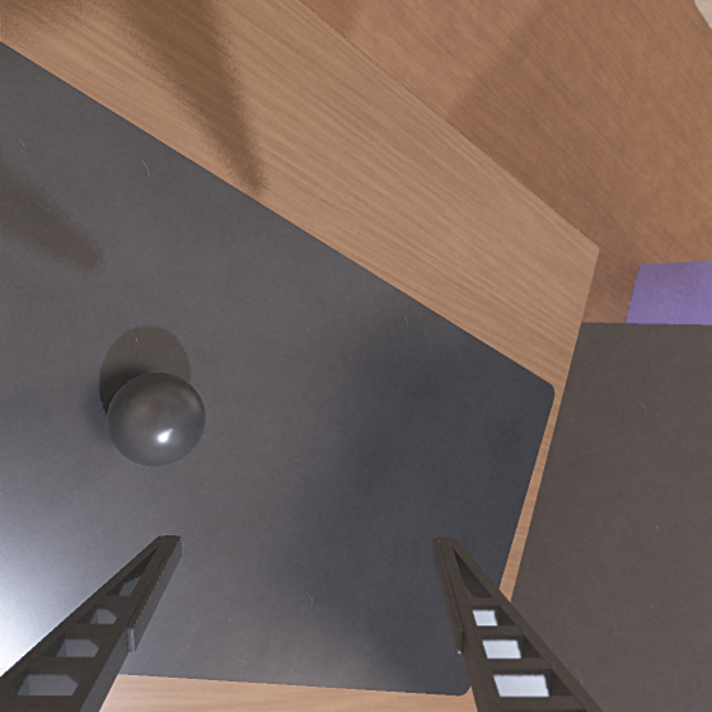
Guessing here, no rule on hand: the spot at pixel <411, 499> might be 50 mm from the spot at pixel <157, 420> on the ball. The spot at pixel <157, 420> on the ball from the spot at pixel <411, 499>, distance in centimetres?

18.8 cm

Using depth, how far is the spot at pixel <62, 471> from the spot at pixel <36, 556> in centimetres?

3.6 cm

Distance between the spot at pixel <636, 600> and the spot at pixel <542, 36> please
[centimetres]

168.2 cm

